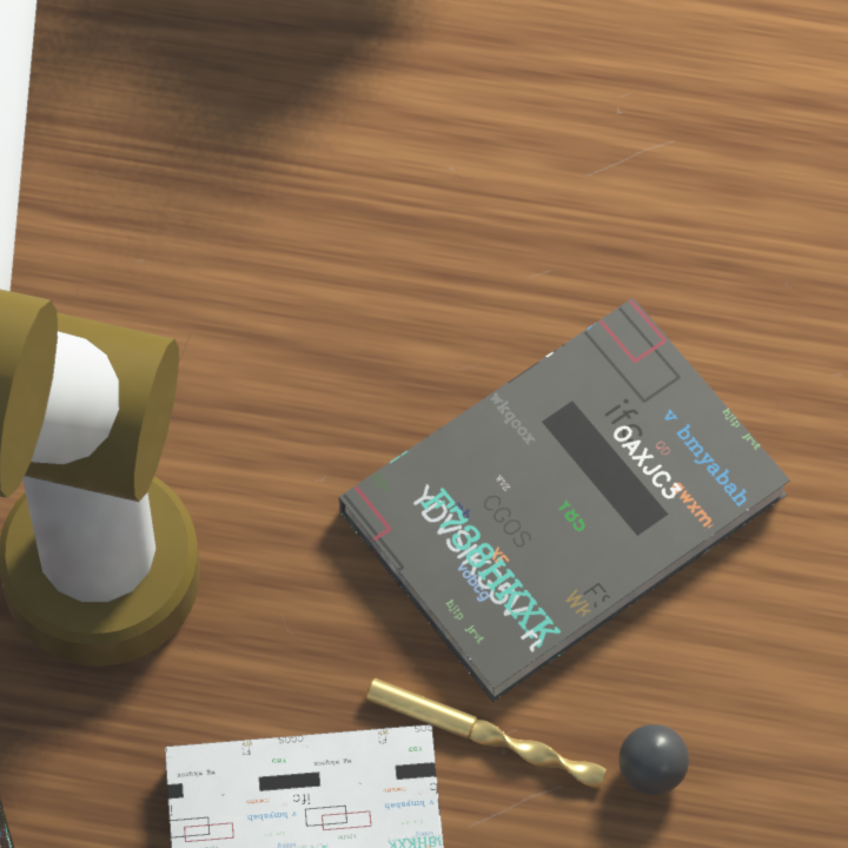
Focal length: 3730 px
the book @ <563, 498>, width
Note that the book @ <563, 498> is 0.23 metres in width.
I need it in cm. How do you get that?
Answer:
True size = 23.0 cm (given)
No estimate is needed, so the answer is 23.0 cm.
